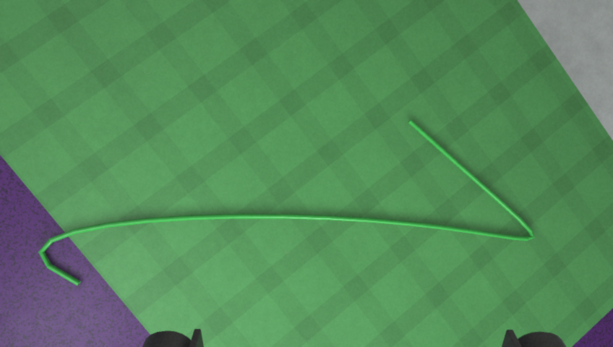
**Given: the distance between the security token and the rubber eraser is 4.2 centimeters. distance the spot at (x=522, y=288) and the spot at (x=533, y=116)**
Somewhere around 16.1 centimeters.

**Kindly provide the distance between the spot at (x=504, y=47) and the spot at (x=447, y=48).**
approx 5.7 centimeters

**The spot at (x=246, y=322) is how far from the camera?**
It's about 35.7 centimeters away.

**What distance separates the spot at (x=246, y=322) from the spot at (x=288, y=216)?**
approx 9.5 centimeters

